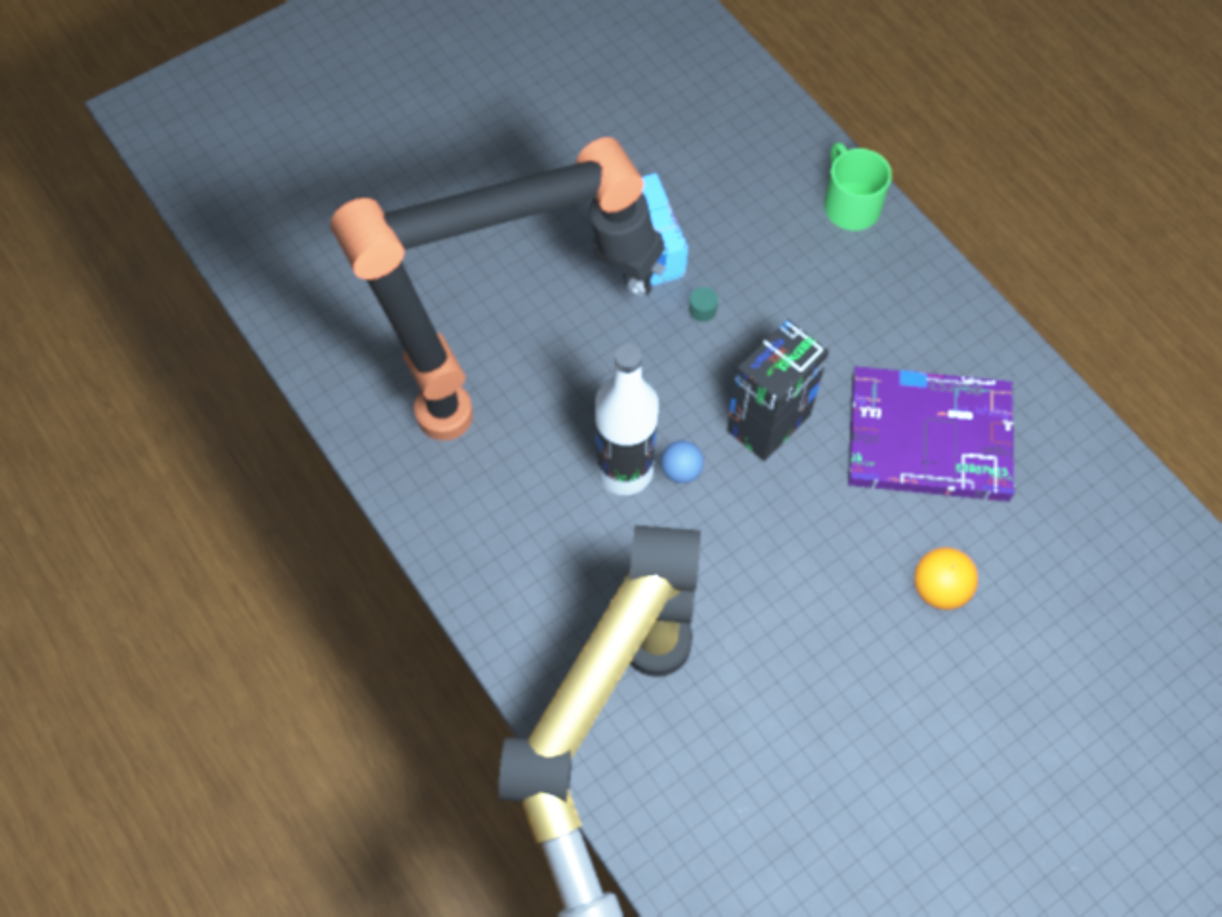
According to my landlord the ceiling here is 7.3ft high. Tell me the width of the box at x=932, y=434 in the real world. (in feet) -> 0.7ft
